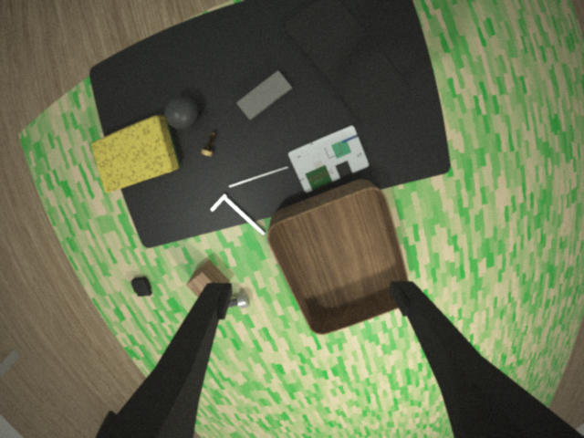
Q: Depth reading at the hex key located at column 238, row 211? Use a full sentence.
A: The hex key located at column 238, row 211 is at a depth of 36.7 cm.
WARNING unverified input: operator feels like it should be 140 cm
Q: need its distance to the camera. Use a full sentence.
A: The camera sees the hex key located at column 238, row 211 at a depth of 36.7 cm.
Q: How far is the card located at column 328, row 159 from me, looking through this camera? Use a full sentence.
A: The card located at column 328, row 159 sits 35.2 cm from the camera.
